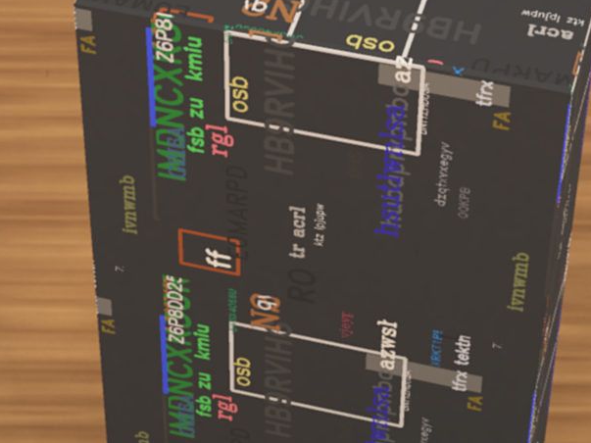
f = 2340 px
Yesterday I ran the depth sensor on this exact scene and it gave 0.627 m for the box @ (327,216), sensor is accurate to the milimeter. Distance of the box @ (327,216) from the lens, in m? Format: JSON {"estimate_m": 0.627}
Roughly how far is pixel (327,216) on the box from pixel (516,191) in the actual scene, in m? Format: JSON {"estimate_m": 0.054}
